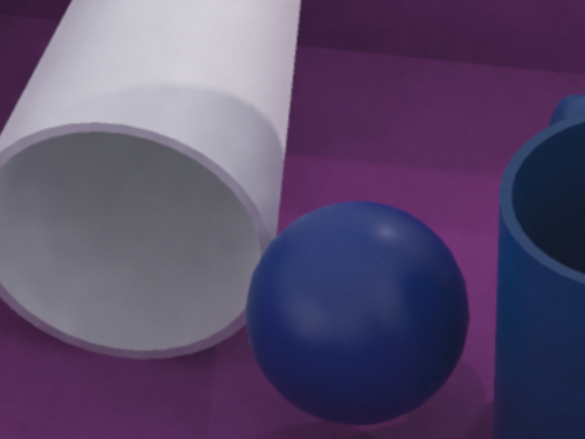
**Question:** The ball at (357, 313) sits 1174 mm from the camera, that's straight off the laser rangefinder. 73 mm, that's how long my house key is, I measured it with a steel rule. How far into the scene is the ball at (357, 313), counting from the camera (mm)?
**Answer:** 1174 mm

